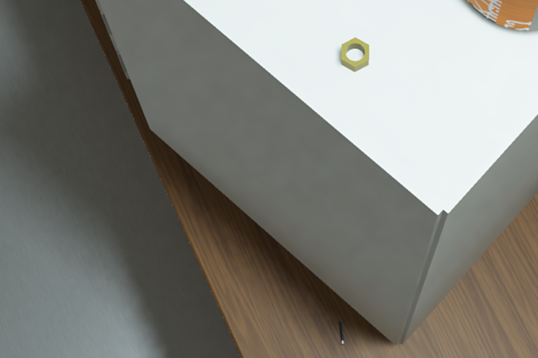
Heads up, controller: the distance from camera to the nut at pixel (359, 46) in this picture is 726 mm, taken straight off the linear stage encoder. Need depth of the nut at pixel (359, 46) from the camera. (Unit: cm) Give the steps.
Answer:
Distance ≈ 72.6 cm (from the question)
So the depth is 72.6 cm.
